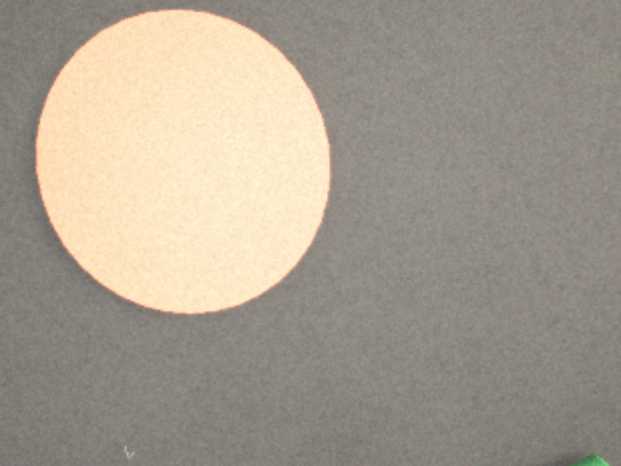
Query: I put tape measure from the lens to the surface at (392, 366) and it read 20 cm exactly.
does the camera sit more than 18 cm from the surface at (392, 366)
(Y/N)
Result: Y.
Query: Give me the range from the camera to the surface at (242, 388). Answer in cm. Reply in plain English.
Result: Depth: 19.6 cm.
